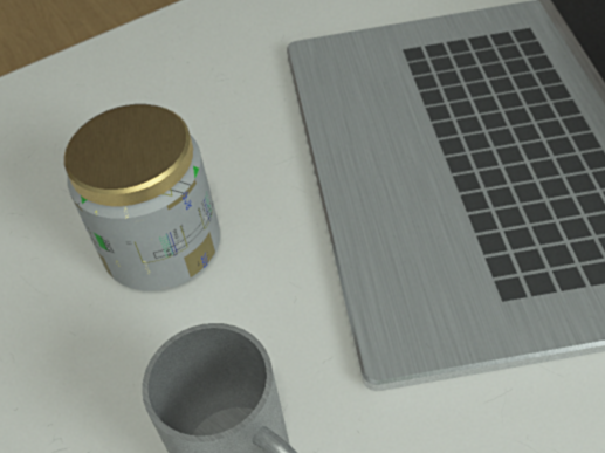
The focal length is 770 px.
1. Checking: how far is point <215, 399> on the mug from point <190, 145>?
15.6cm
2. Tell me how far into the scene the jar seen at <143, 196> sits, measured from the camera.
46.1cm
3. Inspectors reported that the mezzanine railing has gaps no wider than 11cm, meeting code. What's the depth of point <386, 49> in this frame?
66.2cm
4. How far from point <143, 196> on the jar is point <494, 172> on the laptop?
25.5cm
